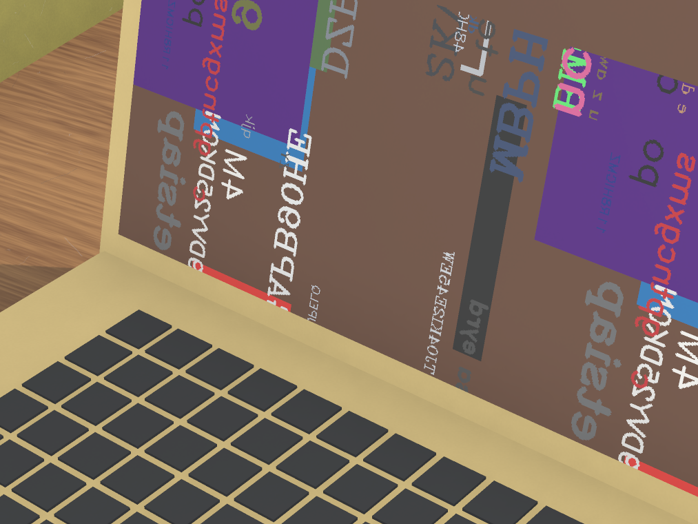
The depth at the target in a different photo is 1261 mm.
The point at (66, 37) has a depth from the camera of 847 mm.
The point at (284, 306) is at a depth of 622 mm.
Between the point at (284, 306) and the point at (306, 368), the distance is 25 mm.
